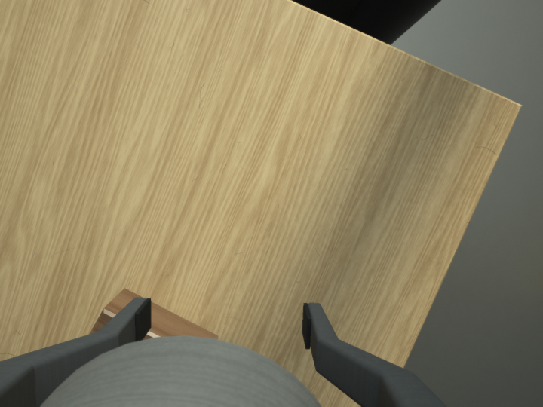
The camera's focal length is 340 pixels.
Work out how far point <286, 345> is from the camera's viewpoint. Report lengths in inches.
Approximately 9 in.
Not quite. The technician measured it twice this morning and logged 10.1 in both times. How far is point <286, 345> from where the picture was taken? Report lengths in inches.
10.1 in.
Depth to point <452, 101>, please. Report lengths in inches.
Approximately 9.6 in.
